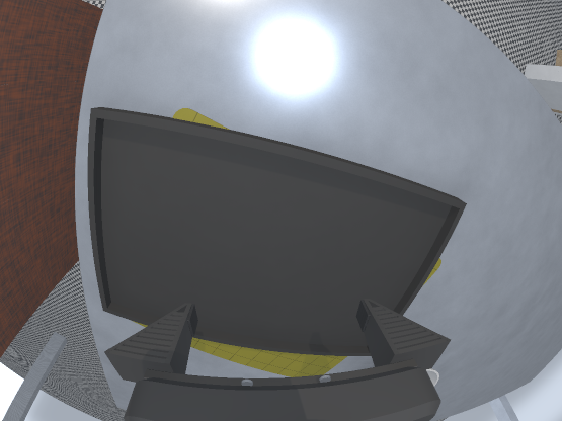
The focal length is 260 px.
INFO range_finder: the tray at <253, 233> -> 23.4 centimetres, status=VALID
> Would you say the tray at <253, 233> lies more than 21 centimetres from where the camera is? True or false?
True
